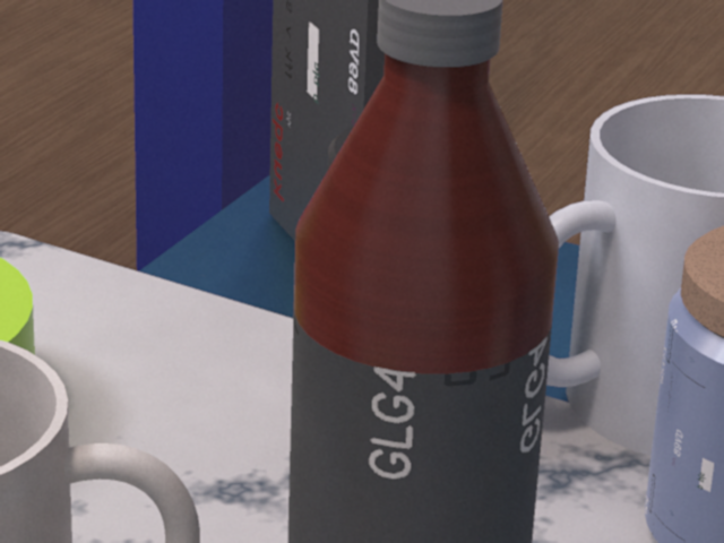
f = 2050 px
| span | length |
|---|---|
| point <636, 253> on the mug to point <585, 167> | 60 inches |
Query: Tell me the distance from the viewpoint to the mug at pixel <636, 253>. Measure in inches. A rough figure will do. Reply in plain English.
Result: The depth is 23 inches.
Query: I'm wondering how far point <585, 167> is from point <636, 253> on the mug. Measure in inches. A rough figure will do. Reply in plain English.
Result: It comes to 60 inches.
